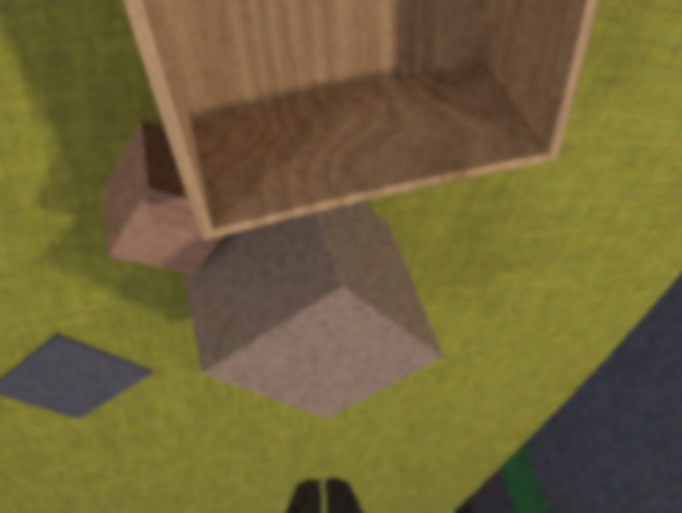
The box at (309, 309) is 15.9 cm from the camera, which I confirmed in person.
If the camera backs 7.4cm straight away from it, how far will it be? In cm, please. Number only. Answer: 23.3
